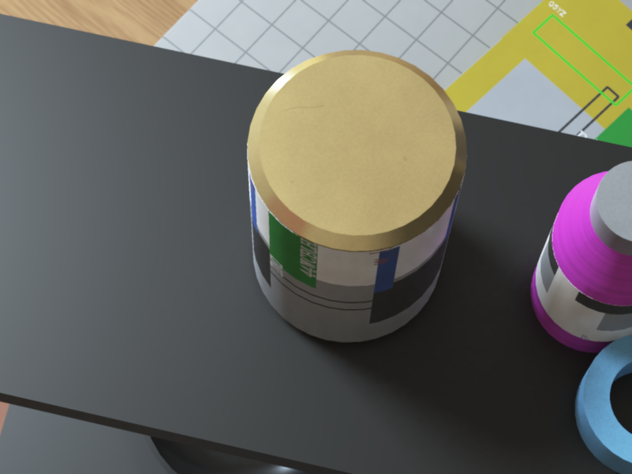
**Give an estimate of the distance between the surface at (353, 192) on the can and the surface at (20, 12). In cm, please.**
About 152.6 centimetres

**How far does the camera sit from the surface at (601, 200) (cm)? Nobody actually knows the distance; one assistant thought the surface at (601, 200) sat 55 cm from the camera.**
About 56.8 centimetres

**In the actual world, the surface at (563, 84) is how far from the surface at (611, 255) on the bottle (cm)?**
About 73.9 centimetres

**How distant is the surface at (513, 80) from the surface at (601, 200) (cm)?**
About 74.4 centimetres

